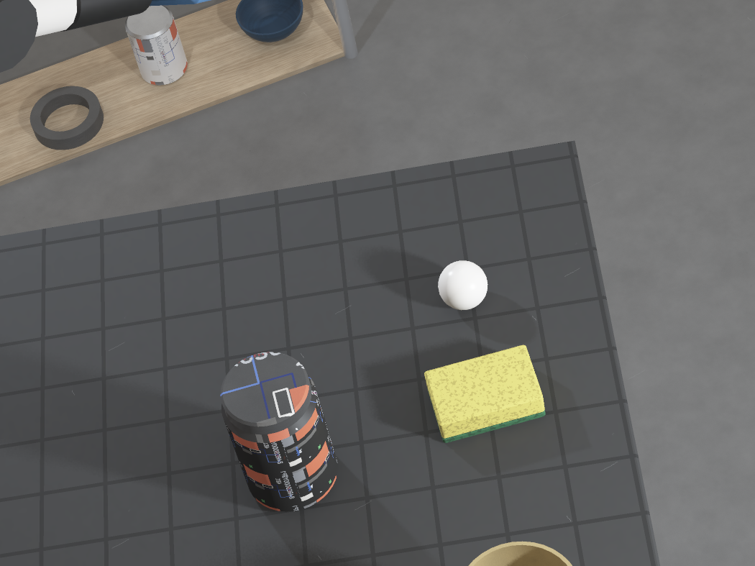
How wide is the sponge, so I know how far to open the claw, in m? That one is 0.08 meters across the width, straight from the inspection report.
0.08 meters

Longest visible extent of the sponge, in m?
0.11 meters

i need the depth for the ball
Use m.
2.29 meters

